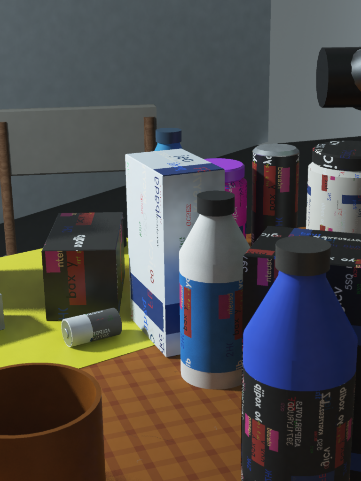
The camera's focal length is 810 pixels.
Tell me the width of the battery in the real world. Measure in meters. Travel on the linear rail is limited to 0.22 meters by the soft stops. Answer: 0.026 meters
